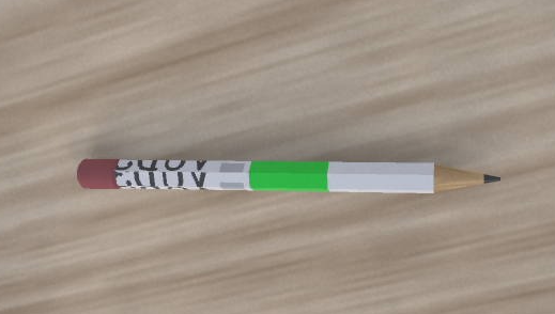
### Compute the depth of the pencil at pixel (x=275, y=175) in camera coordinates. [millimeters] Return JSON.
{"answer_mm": 199}

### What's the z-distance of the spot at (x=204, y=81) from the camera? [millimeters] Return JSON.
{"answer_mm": 205}

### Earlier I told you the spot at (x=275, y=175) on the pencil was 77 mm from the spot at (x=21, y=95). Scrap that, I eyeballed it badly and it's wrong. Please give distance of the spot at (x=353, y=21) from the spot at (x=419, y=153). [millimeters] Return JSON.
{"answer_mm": 39}

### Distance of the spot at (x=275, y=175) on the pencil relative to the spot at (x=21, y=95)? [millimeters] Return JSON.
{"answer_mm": 78}

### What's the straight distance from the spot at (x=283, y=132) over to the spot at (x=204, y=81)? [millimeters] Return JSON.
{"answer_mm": 26}

